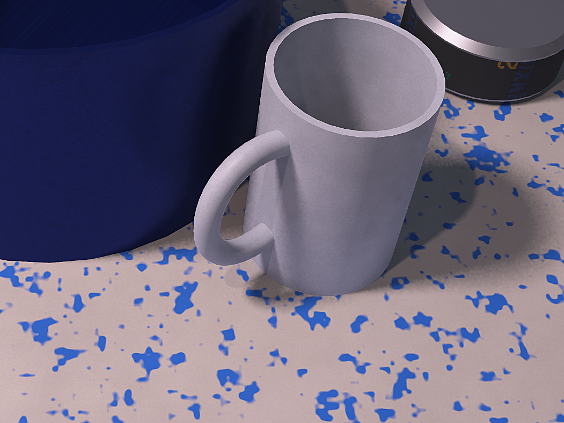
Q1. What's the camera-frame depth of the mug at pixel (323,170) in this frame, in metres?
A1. 0.363

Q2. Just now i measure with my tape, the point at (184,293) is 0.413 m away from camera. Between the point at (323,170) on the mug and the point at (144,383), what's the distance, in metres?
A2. 0.106

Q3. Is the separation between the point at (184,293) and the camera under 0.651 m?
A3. Yes

